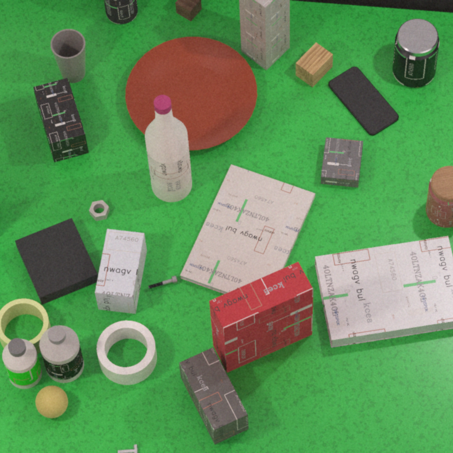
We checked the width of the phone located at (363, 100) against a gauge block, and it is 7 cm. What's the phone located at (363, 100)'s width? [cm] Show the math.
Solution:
Actual size = 7.0 cm, as given
Answer: 7.0 cm
